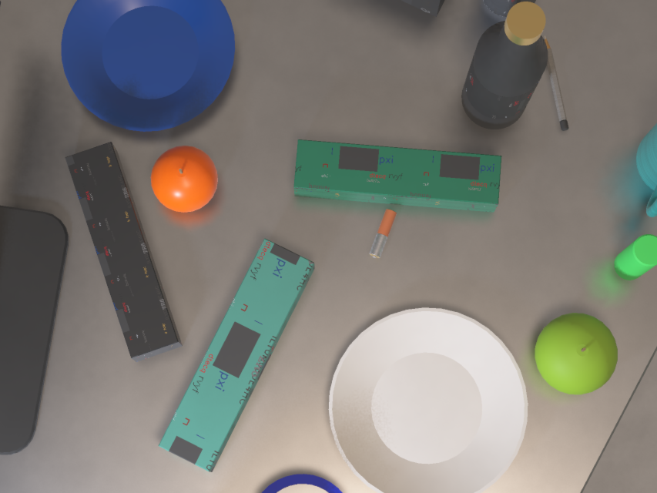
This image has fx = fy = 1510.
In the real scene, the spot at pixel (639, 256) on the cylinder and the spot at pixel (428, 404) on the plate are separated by 0.2 m, point to point.
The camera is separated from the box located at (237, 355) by 1.3 m.
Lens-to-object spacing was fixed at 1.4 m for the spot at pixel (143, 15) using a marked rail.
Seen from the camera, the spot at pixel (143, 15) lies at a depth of 1.4 m.
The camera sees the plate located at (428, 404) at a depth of 1.3 m.
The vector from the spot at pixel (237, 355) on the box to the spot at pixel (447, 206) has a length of 0.2 m.
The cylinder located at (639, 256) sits 1.3 m from the camera.
